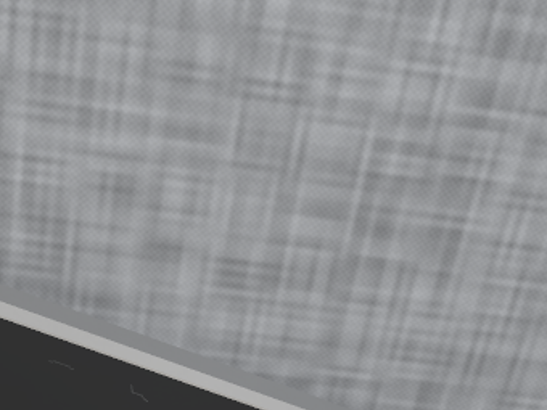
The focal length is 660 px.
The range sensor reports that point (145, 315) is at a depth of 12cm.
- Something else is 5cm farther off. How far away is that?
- 17cm
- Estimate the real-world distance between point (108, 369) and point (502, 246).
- 7.2cm
